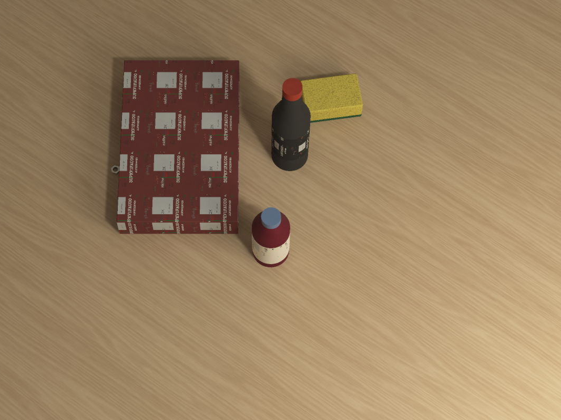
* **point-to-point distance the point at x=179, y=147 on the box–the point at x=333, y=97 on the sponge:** 0.27 m
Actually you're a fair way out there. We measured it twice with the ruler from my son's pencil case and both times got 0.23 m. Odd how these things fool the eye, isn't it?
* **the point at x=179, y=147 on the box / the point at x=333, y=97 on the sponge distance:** 0.23 m
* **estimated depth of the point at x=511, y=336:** 1.83 m
